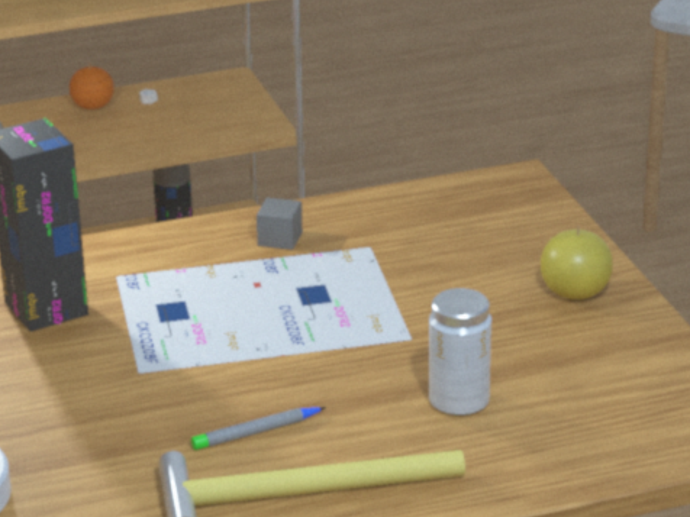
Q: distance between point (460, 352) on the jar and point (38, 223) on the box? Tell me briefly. Estimated: 48 centimetres.
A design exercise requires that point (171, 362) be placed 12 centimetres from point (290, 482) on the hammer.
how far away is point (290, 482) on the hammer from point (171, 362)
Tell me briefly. Estimated: 28 centimetres.
